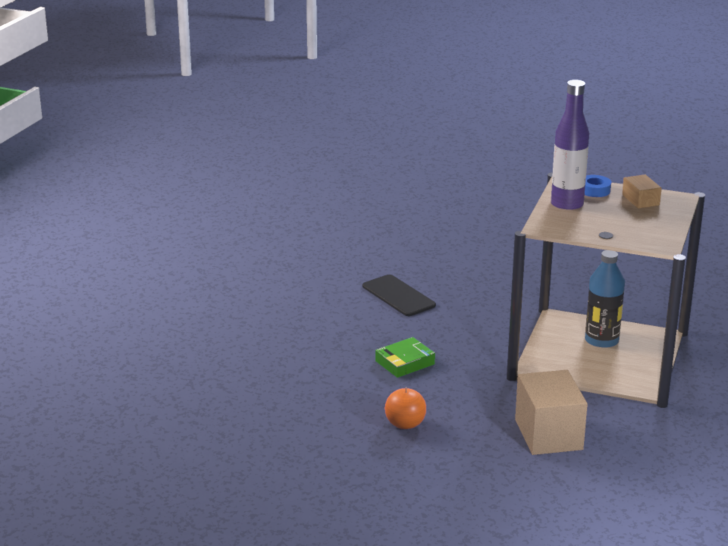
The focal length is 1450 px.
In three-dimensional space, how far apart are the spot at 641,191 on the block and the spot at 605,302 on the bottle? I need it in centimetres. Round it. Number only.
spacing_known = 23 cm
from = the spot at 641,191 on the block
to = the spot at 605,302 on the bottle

23

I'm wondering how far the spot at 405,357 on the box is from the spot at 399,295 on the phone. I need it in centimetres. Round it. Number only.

27

